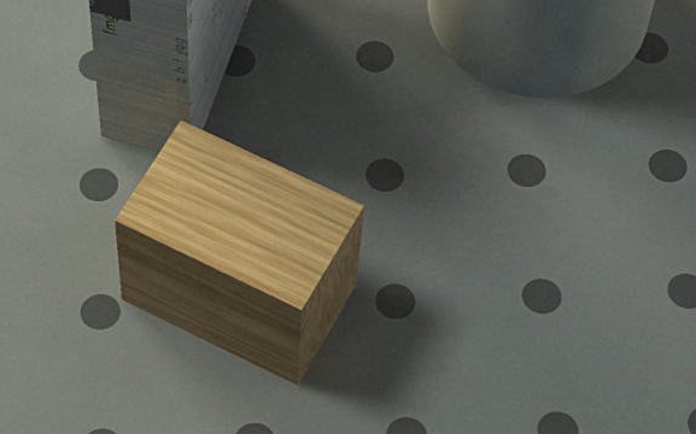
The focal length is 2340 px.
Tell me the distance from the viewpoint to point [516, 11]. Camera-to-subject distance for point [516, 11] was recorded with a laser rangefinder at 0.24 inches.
About 33.4 inches, going by the photo. Is 0.24 inches a typo?
